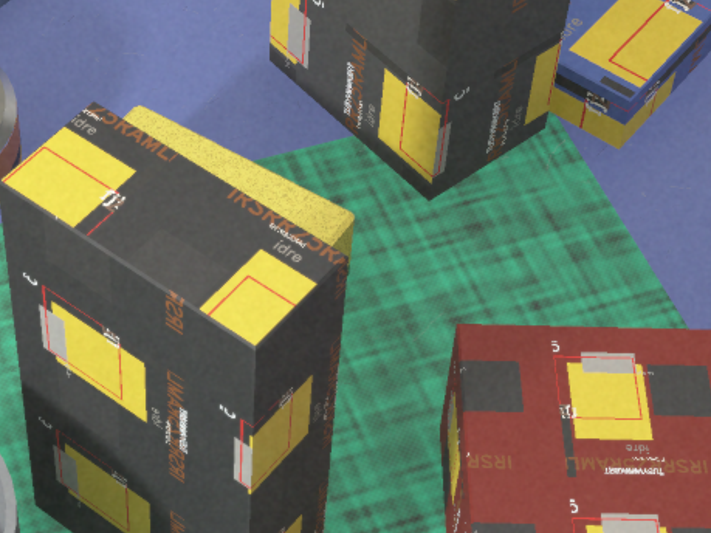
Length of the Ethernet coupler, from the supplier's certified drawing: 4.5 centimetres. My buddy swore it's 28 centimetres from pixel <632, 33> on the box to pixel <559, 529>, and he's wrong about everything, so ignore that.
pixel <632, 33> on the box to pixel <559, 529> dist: 26 centimetres
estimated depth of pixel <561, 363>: 64 centimetres
